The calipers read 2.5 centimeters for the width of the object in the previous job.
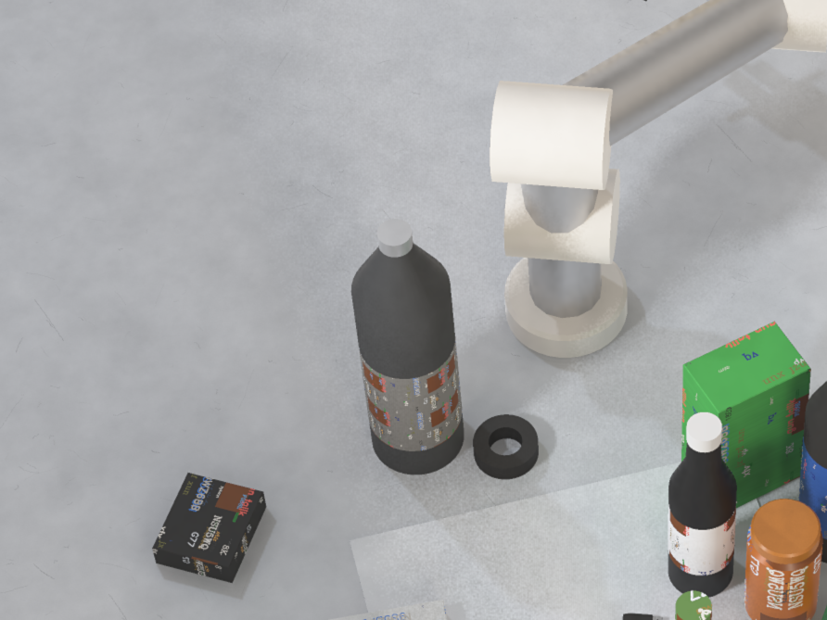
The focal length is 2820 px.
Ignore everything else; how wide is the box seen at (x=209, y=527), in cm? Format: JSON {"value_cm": 8}
